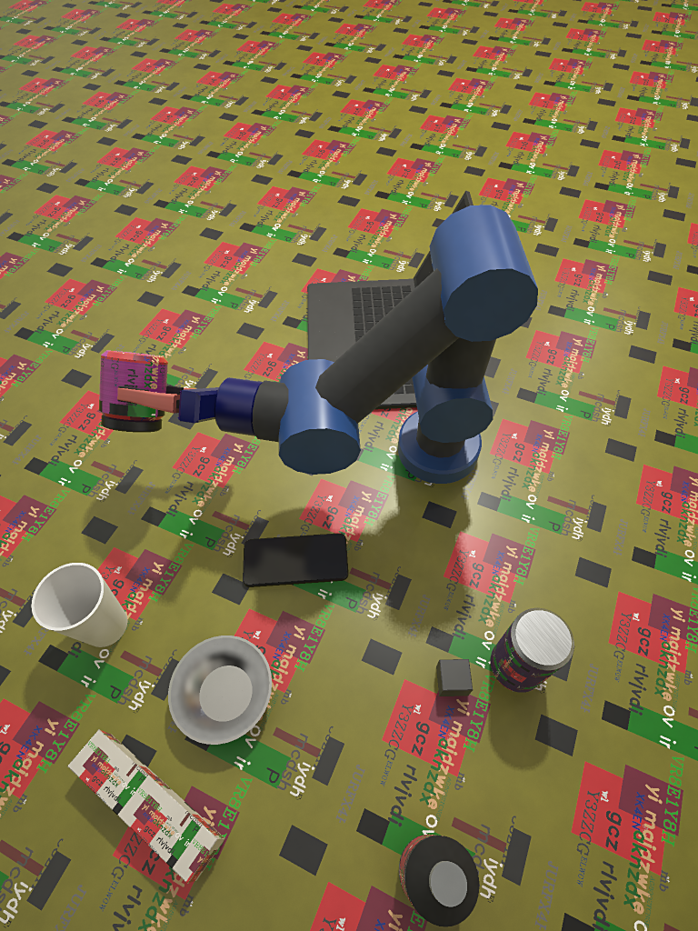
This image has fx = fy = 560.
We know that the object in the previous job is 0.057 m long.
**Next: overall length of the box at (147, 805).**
Probably 0.183 m.

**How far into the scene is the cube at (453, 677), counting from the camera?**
Around 0.656 m.

